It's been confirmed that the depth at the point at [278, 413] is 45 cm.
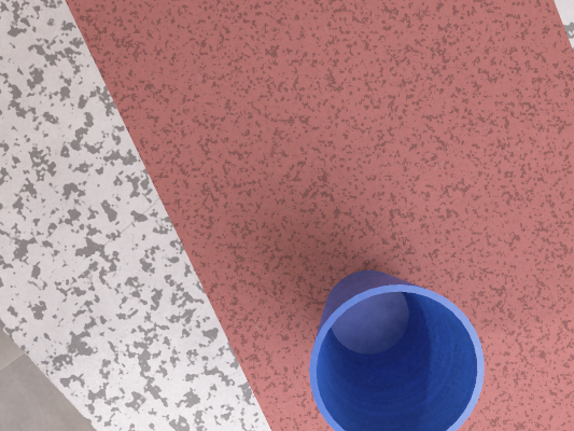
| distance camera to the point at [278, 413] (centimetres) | 45 |
